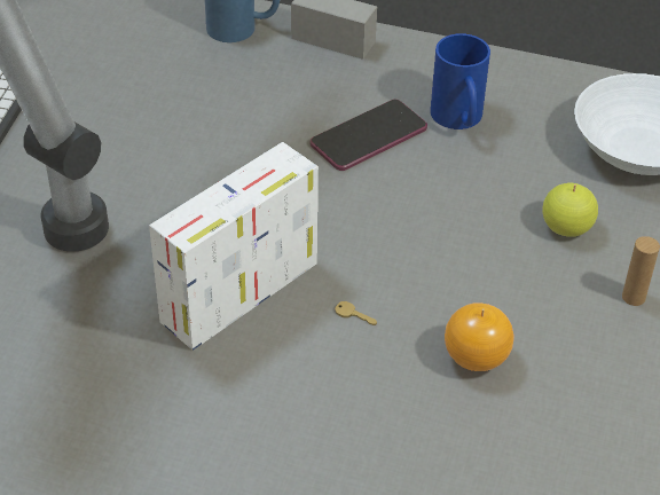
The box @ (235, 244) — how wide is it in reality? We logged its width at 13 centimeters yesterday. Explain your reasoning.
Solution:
Physical span = 13.0 cm (from the question)
So the width is 13.0 cm.
